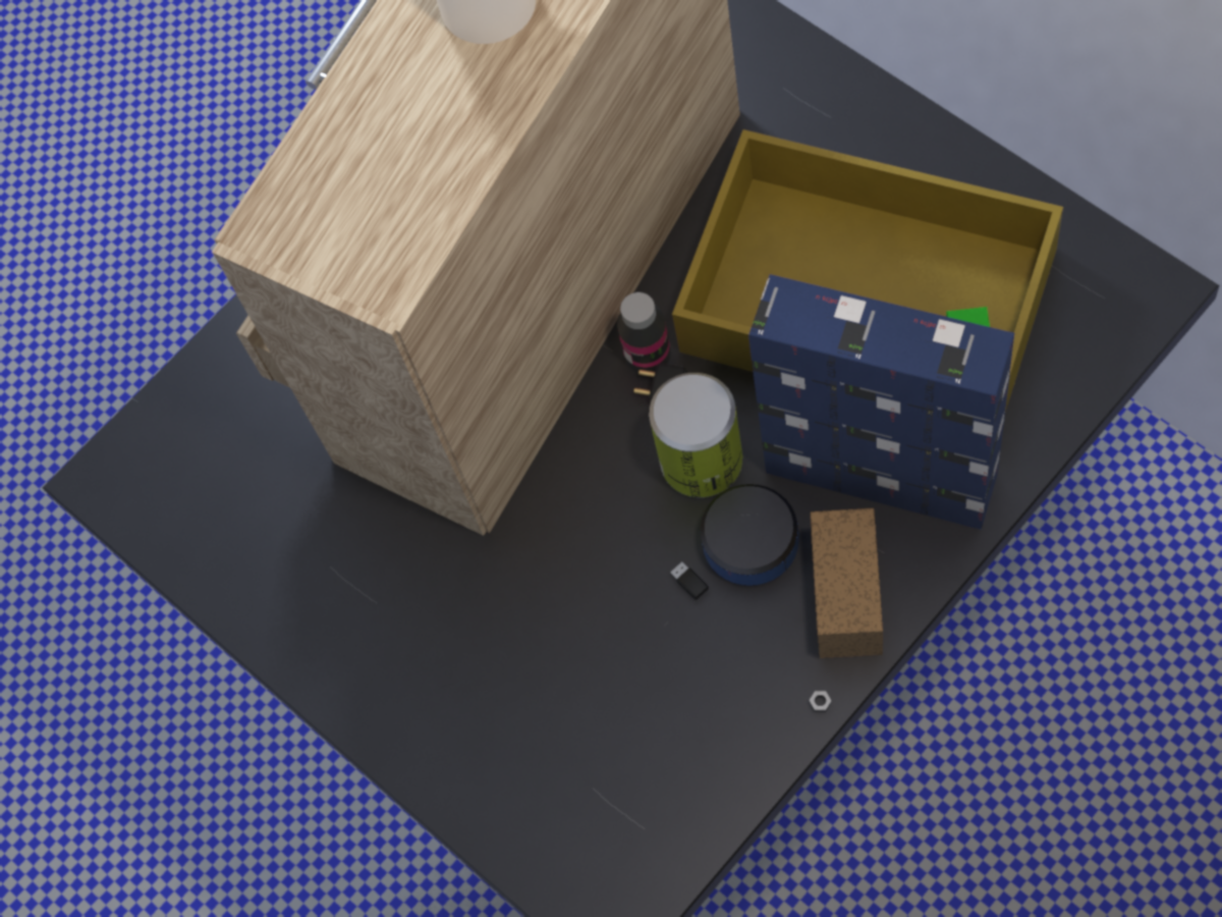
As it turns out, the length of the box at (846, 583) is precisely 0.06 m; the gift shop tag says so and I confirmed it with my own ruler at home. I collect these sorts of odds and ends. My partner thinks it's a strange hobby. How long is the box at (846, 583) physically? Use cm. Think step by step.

Physical size: about 6.0 cm (from the question)
There's nothing to calculate: the length is 6.0 cm.
